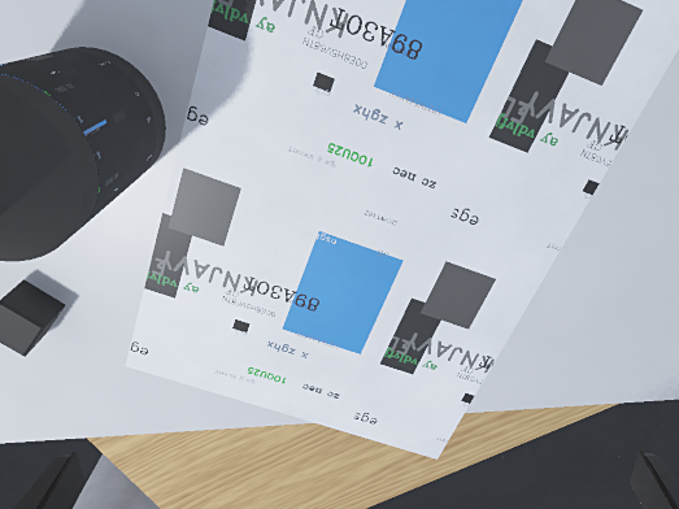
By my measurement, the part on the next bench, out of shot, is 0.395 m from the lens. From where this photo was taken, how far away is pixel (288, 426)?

0.38 m

